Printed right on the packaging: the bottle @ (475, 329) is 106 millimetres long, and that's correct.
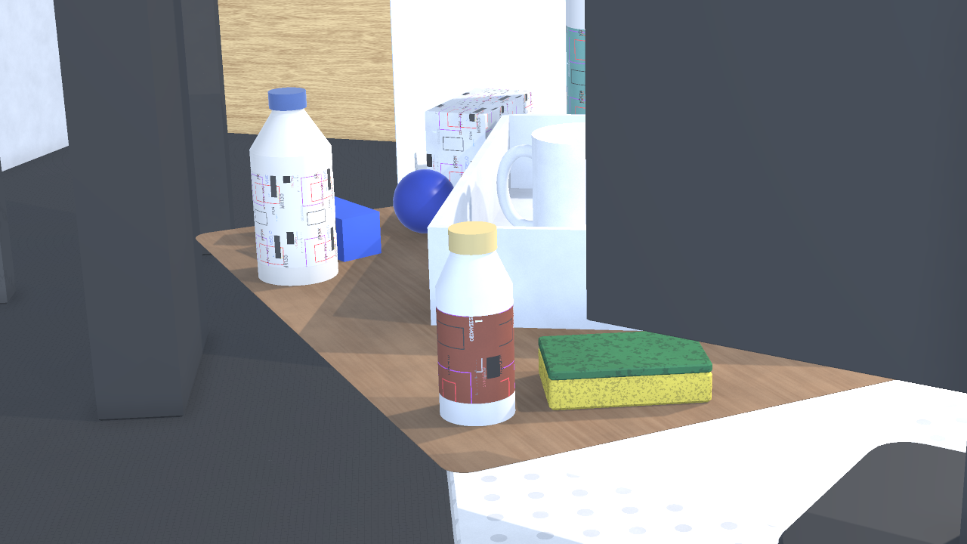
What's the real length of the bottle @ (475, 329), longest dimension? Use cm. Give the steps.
True size = 10.6 cm (given)
Answer: 10.6 cm
